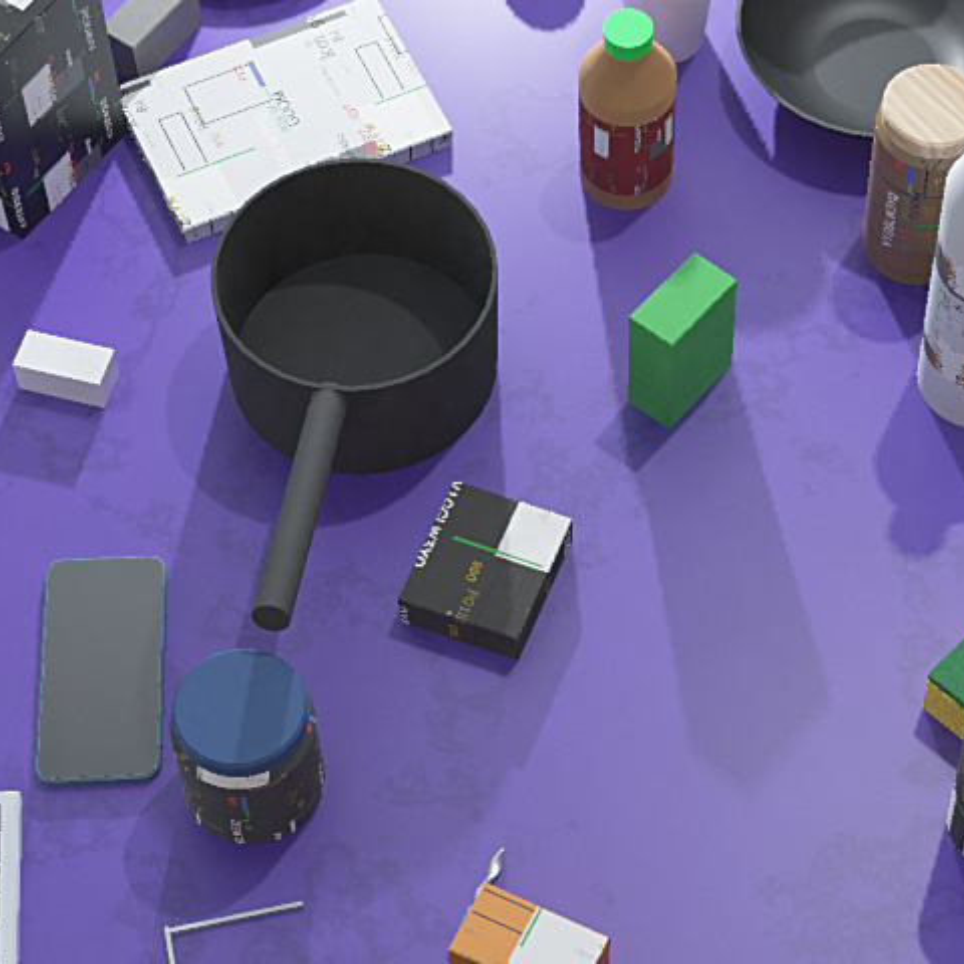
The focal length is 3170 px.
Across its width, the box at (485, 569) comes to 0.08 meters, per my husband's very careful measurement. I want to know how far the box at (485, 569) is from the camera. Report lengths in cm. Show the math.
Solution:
Real size = 8.0 cm (your figure)
Edges: (425, 542), (544, 595)
Apparent size = sqrt((544 - 425)^2 + (595 - 542)^2) = 130 px
Distance from the camera = focal length * real size / apparent size = 3170 * 8.0 / 130 = 195.1 cm
